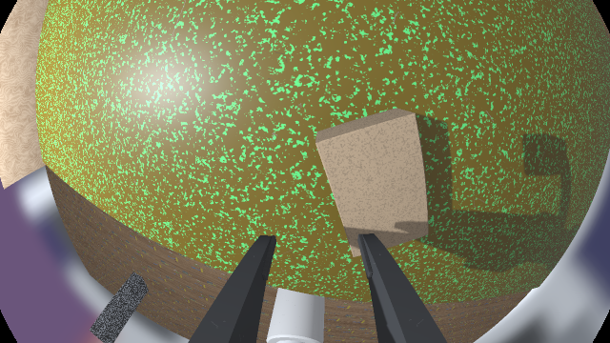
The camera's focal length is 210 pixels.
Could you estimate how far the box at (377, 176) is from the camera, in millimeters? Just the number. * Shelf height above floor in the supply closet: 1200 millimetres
116
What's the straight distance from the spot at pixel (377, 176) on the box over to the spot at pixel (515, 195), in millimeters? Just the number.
194
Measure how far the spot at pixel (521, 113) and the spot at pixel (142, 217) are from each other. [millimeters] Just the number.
427
